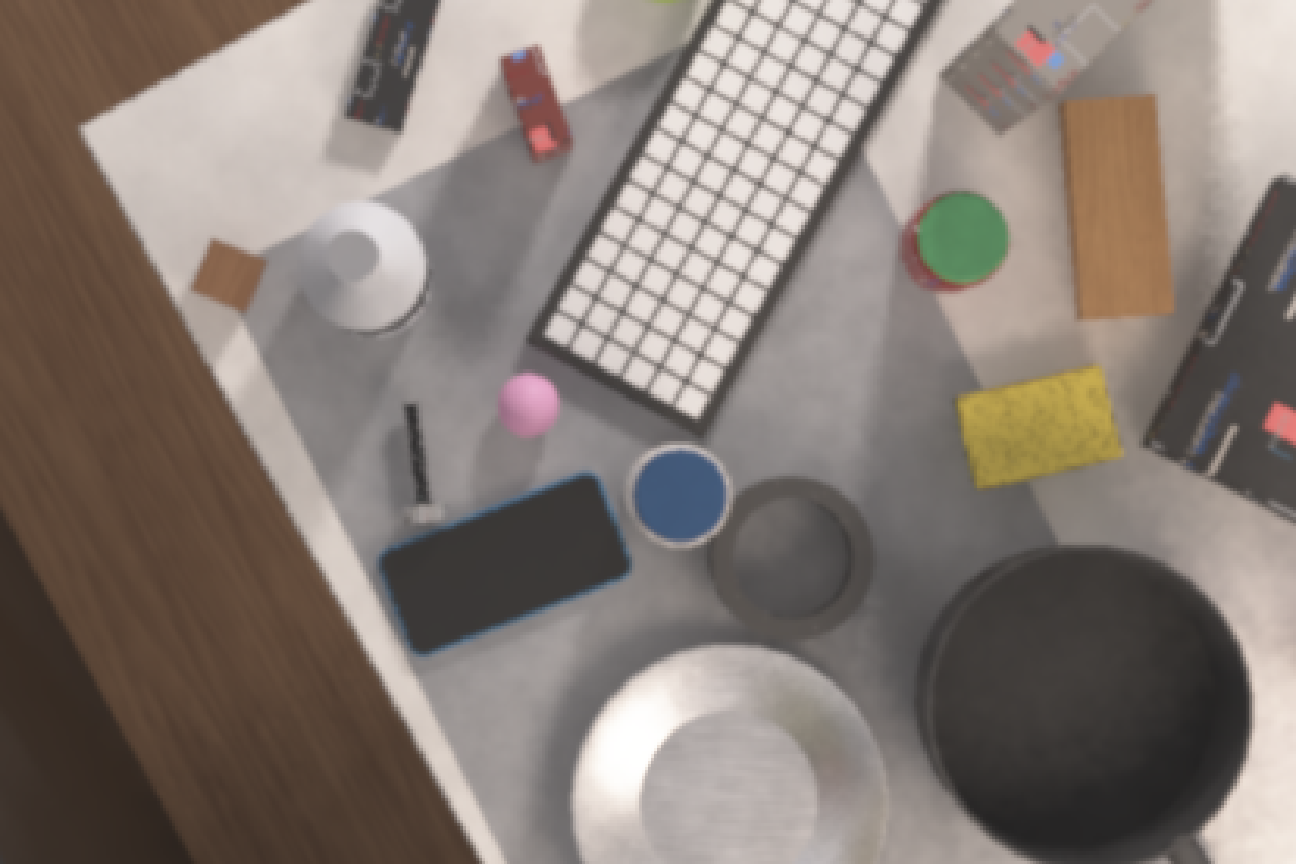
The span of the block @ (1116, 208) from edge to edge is 0.2 ft.
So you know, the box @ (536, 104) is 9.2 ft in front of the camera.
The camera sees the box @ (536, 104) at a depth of 9.2 ft.
